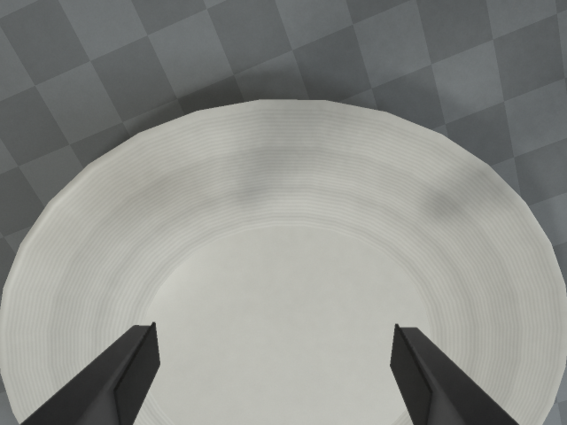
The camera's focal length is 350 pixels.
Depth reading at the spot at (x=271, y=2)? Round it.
13 cm.

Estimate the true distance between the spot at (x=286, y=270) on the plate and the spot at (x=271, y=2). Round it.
11 cm.

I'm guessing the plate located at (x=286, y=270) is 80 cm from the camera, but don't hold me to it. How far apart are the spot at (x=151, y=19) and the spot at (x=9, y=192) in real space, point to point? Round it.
10 cm.

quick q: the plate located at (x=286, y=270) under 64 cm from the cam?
Yep.

